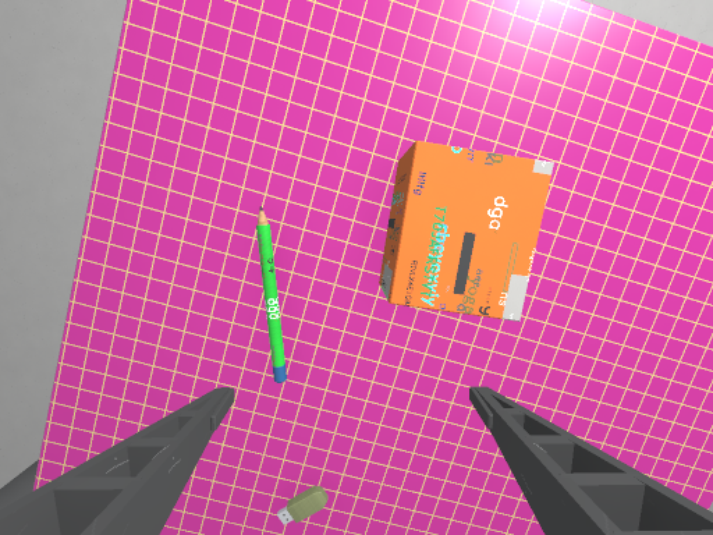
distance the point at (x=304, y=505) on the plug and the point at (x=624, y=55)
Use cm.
45.9
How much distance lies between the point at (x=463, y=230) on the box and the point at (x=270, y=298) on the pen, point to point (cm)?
15.8
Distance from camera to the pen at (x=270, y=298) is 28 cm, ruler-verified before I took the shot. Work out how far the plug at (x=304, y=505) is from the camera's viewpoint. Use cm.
30.7
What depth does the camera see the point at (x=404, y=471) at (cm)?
31.7
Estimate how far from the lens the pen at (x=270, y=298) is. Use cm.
28
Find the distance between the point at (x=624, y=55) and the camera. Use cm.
27.2
